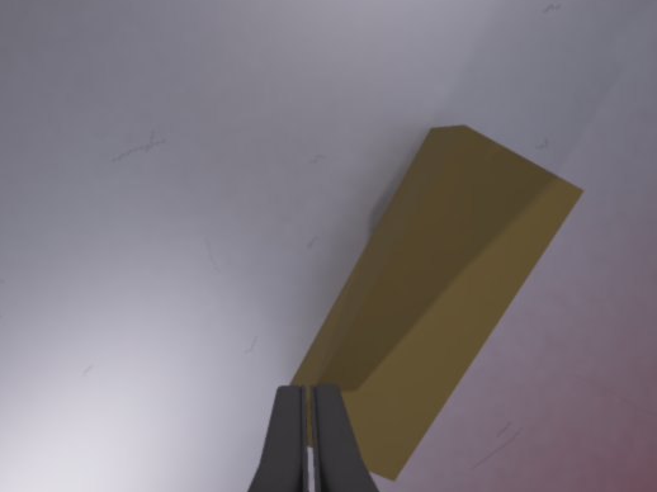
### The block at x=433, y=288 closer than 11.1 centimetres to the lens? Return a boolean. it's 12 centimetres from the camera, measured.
false

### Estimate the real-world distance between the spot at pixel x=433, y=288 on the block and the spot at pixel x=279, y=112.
around 7.3 centimetres

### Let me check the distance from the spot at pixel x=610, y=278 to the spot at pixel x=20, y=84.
around 21.3 centimetres

